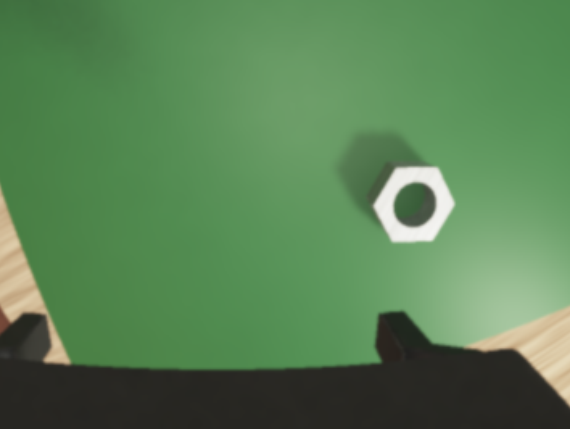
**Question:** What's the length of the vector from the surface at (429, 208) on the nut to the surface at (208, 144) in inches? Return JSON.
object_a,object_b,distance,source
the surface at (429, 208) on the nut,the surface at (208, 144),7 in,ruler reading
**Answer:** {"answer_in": 7}

